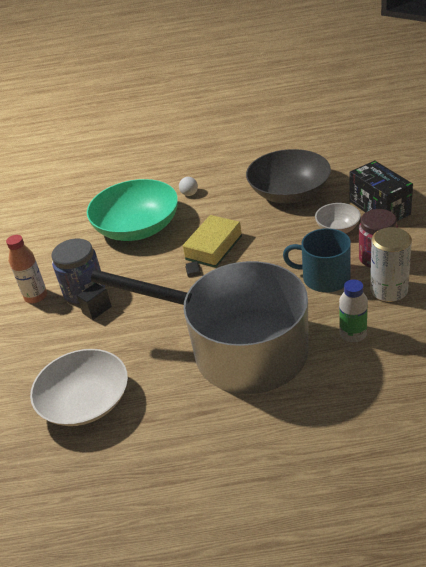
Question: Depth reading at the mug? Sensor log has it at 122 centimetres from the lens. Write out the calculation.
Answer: Distance from the camera ≈ 122.0 cm (from the question)
There's nothing to calculate: the depth is 122.0 cm.
